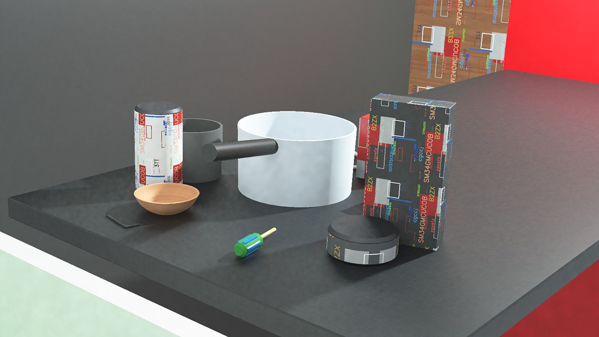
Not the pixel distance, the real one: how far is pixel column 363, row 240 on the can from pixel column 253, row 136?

26.3 cm.

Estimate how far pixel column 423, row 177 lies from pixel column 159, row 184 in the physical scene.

36.8 cm.

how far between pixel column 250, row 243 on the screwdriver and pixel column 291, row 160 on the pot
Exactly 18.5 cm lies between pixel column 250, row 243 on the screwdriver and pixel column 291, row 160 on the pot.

18.5 cm.

